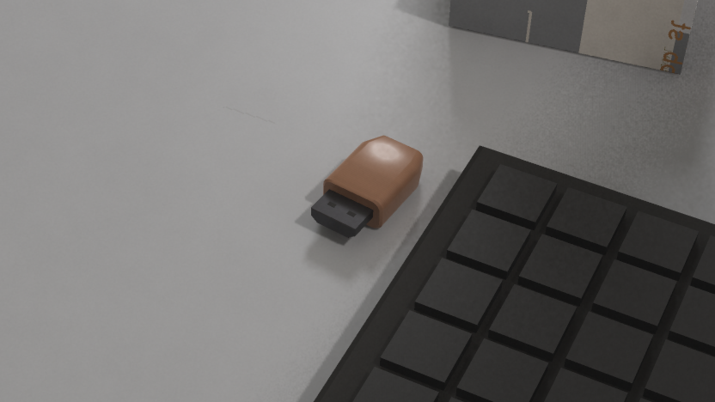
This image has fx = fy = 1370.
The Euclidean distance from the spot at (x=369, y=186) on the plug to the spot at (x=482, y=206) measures 32 mm.
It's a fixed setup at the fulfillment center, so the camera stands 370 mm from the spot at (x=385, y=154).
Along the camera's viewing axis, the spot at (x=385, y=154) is 370 mm out.
